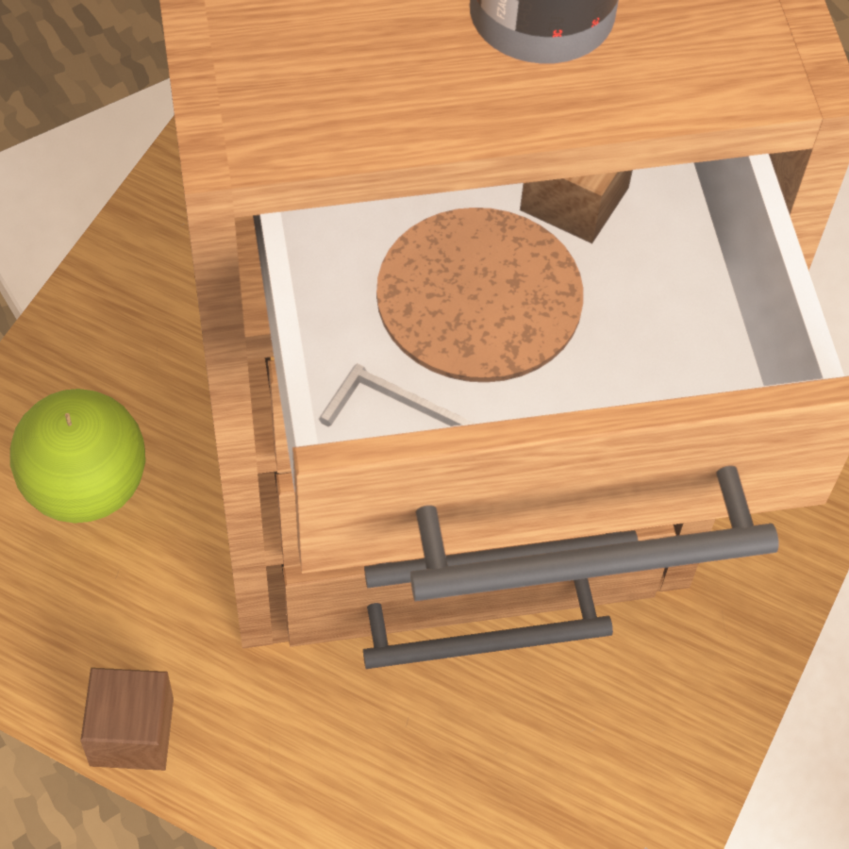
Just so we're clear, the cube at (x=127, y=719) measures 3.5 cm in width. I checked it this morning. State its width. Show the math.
Physical size = 3.5 cm (as stated)
So the width is 3.5 cm.
